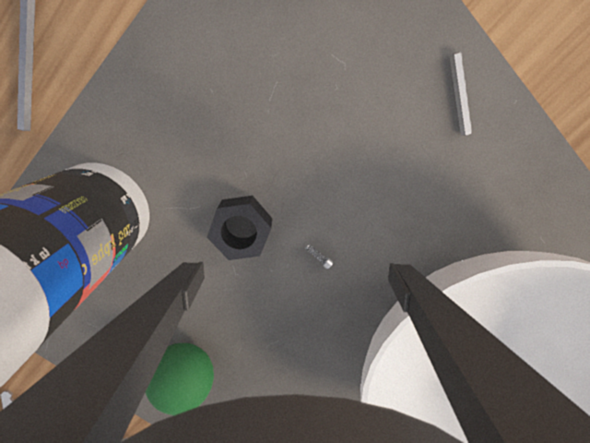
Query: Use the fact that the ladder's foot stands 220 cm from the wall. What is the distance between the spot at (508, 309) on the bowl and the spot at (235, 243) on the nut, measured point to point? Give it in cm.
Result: 18.4 cm
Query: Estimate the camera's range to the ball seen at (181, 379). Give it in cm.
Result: 21.6 cm
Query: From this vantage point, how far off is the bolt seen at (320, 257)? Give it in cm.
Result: 22.5 cm
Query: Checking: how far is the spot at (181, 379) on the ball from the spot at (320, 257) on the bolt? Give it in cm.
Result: 11 cm
